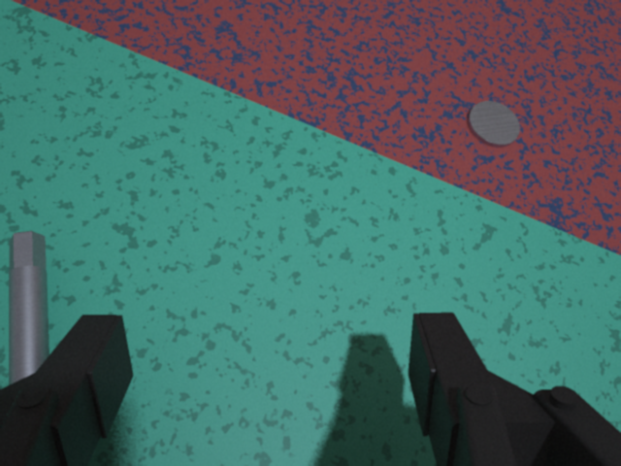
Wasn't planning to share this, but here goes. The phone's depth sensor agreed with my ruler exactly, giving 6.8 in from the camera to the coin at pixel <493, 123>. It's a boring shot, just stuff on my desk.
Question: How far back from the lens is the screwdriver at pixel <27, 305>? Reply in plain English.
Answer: 4.5 in from the camera.

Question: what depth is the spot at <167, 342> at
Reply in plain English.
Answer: The camera is 5 in from the spot at <167, 342>.

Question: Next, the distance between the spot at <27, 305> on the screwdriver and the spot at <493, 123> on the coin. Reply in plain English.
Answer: I get 5.5 in.

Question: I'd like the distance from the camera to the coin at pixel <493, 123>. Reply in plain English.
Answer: No need to estimate: it's 6.8 in.

